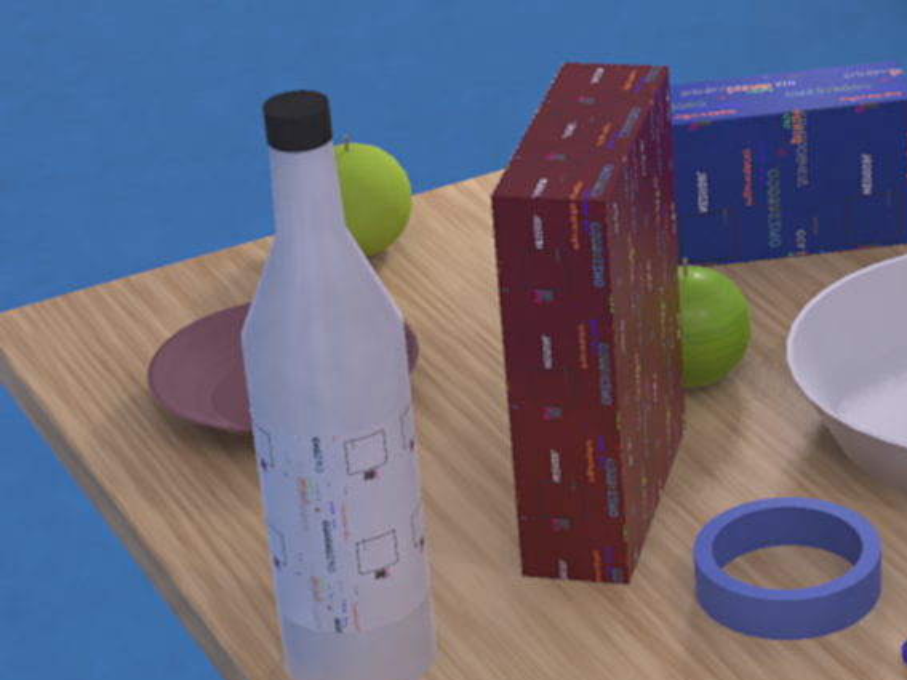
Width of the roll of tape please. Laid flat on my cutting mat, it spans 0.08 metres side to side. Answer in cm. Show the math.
Physical span ≈ 8.0 cm (as stated)
So the width is 8.0 cm.
